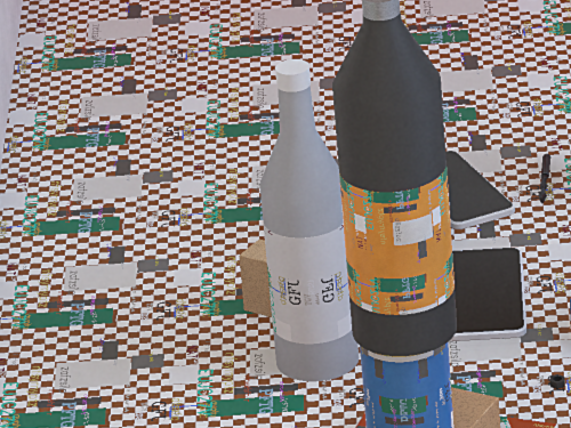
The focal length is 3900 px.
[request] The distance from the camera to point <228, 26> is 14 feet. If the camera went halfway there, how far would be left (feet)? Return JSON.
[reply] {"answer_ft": 7}
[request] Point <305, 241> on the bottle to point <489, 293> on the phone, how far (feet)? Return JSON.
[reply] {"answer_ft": 0.8}
